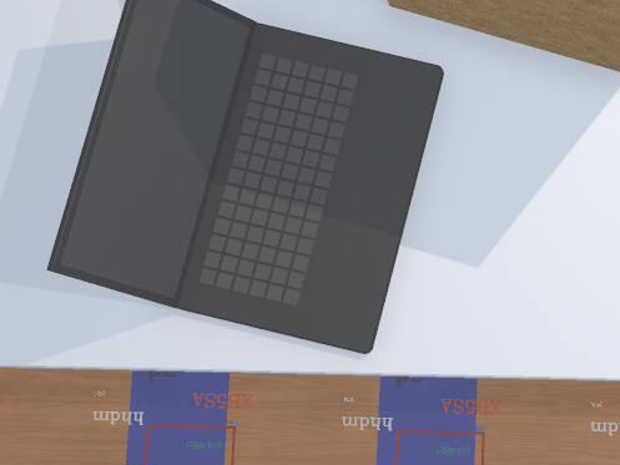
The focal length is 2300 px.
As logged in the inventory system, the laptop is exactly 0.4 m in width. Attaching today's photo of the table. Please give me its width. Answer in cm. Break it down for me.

True size ≈ 40.0 cm, as given
There's nothing to calculate: the width is 40.0 cm.
